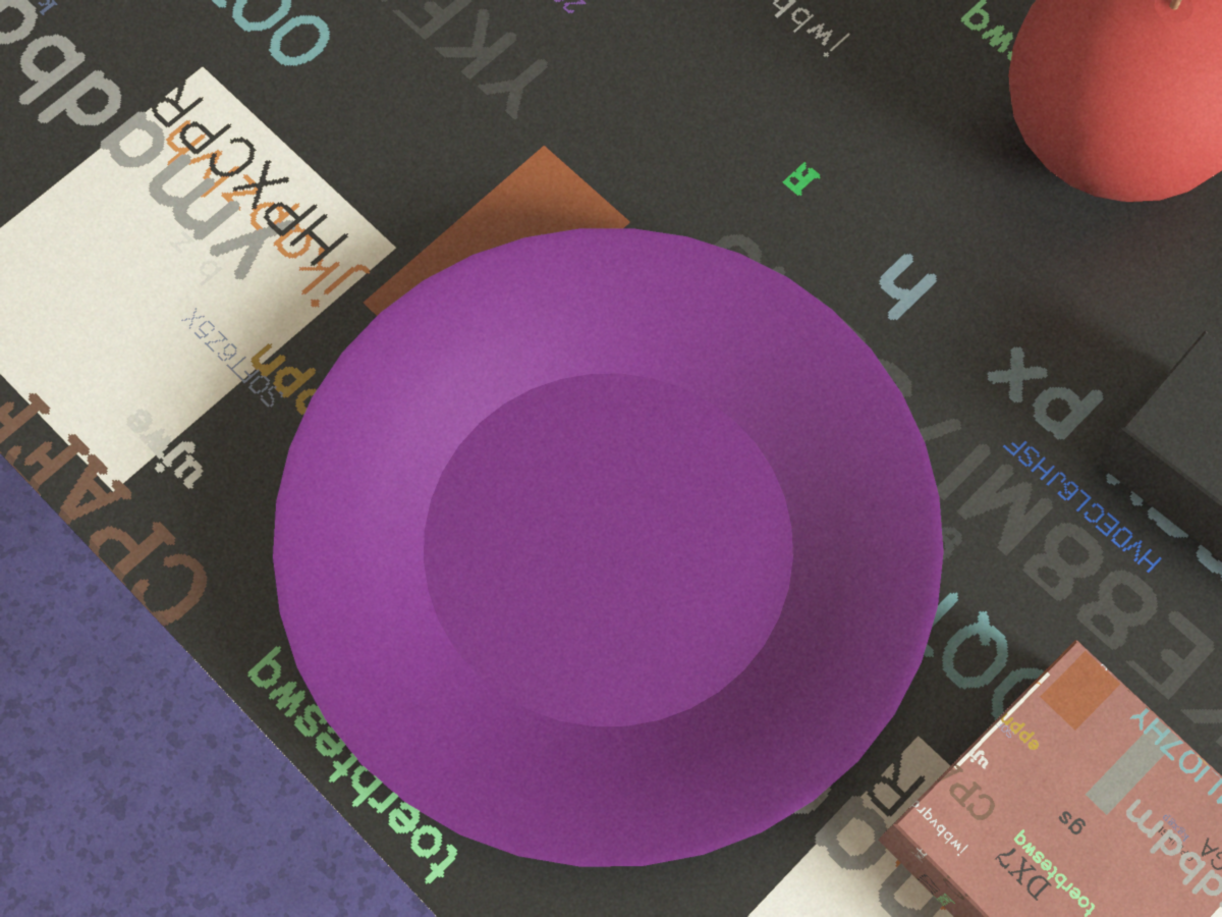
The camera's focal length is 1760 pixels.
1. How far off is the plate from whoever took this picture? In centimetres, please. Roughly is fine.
53
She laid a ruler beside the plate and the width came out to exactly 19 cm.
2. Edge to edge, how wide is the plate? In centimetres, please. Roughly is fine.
19
